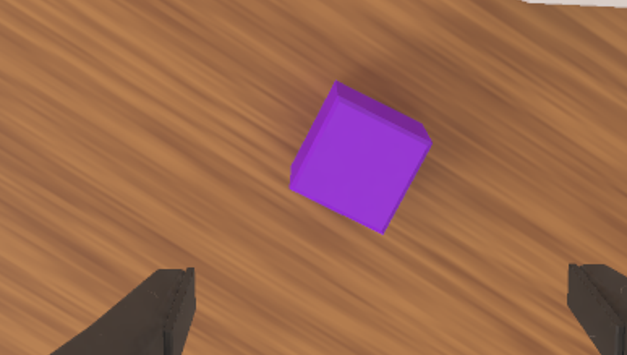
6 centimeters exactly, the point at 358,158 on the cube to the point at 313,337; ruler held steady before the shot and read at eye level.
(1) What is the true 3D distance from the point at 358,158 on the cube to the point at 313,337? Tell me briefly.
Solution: The stated value is 6 centimeters.
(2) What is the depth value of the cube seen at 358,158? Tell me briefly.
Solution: 23 centimeters.
